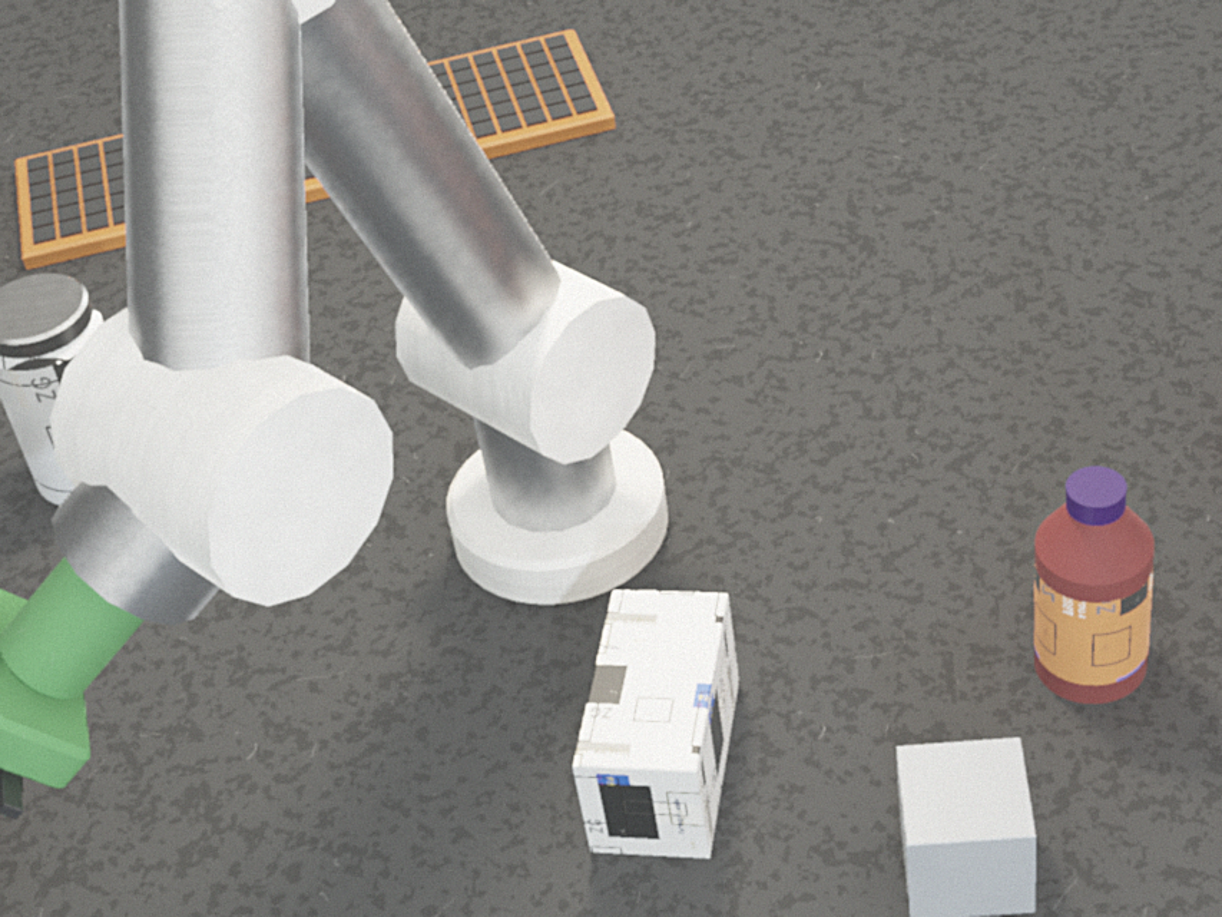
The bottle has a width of 5.8 cm.
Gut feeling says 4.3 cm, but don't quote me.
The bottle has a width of 5.8 cm.
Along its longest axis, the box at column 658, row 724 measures 13.7 cm.
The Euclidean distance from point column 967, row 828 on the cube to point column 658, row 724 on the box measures 16.3 cm.
